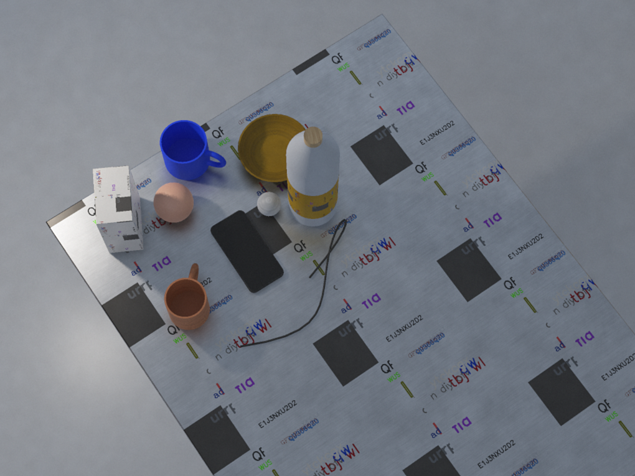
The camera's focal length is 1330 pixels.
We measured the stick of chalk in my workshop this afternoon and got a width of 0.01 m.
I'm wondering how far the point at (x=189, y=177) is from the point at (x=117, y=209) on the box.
0.21 m
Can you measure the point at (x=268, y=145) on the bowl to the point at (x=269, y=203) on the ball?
0.13 m
